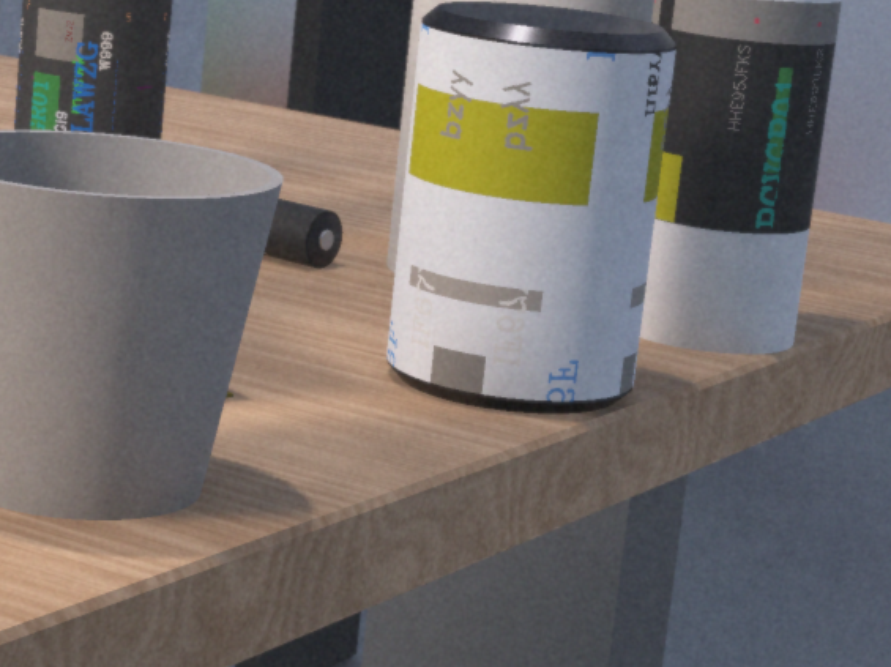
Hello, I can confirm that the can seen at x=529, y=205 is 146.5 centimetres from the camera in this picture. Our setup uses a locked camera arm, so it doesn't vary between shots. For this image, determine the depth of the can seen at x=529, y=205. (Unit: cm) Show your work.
Depth = 146.5 cm, as given
There's nothing to calculate: the depth is 146.5 cm.
